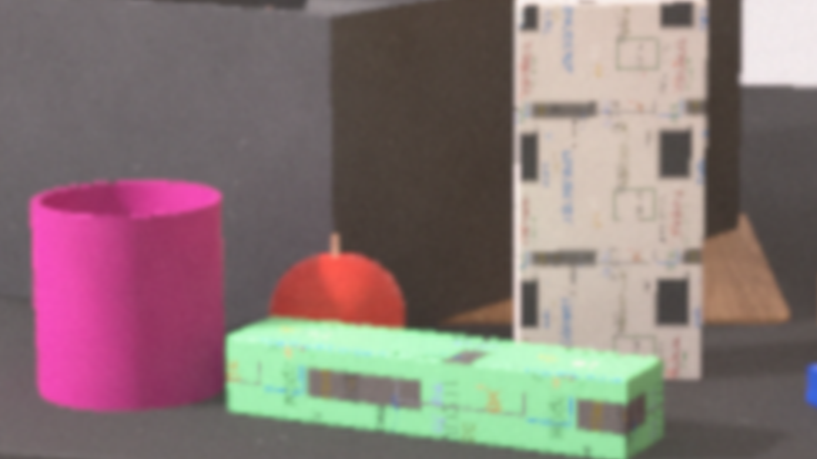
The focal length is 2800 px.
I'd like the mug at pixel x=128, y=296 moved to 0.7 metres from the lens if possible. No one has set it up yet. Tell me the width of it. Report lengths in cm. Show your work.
Depth ~ 133.4 cm
Edges: (39, 299), (223, 292)
Size in pixels = sqrt((223 - 39)**2 + (299 - 292)**2) = 184 px
Actual size = depth * size in pixels / focal length = 133.4 * 184 / 2800 = 8.8 cm
